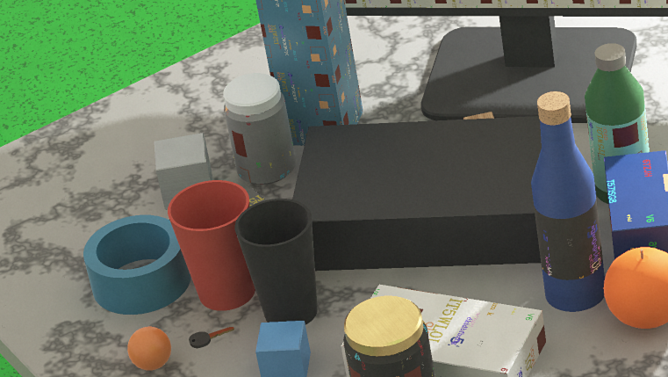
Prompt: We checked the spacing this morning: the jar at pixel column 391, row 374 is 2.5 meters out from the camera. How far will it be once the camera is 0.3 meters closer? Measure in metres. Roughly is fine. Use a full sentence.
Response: It works out to 2.2 meters.

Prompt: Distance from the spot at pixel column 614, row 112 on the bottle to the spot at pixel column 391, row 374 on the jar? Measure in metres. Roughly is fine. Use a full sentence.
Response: Measured in 3D, the distance from the spot at pixel column 391, row 374 on the jar to the spot at pixel column 614, row 112 on the bottle is 0.4 meters.

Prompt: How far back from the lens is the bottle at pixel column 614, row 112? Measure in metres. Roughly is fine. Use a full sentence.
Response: The scene depth at the bottle at pixel column 614, row 112 is 2.8 meters.

